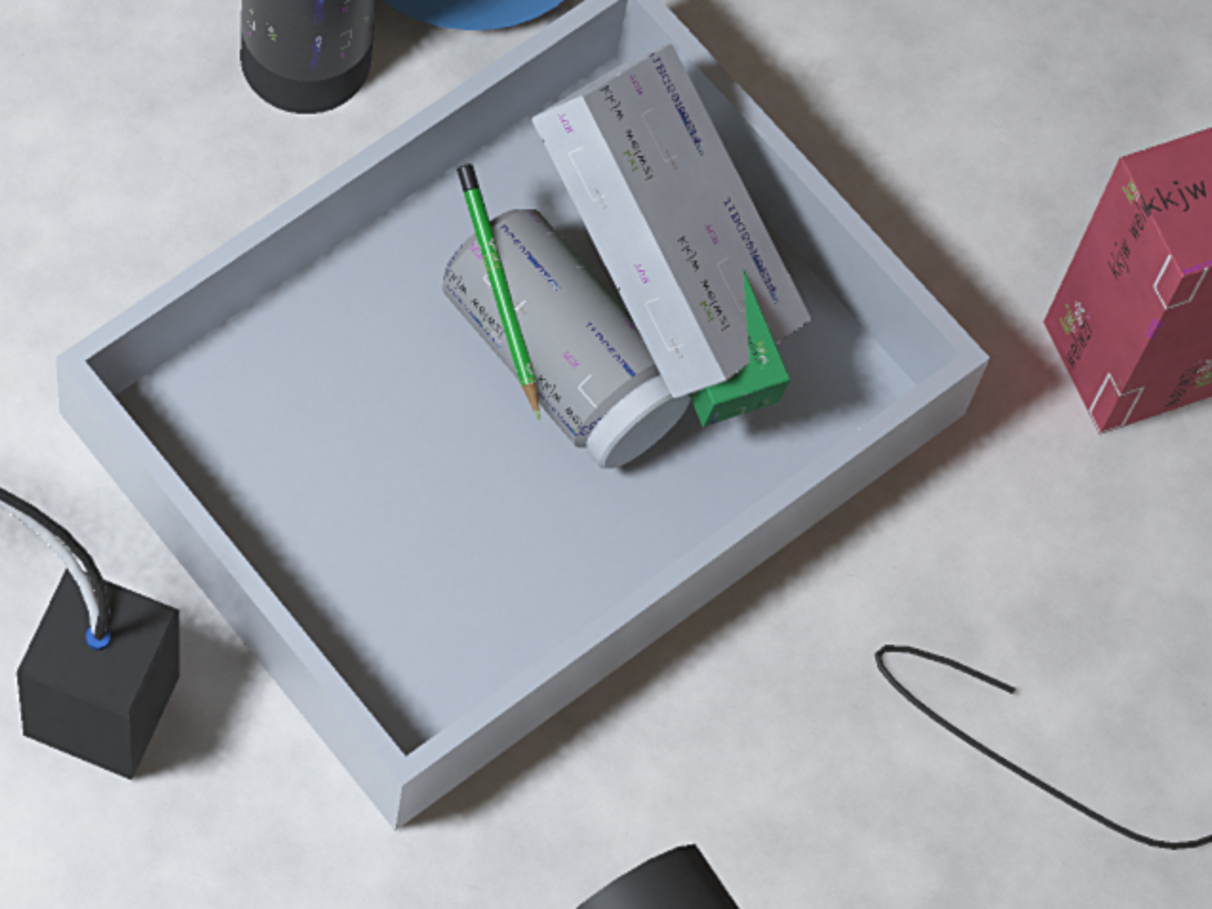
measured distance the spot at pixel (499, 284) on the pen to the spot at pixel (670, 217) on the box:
0.3 ft
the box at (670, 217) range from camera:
6.9 ft
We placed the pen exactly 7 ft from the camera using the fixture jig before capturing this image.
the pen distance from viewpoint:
7 ft
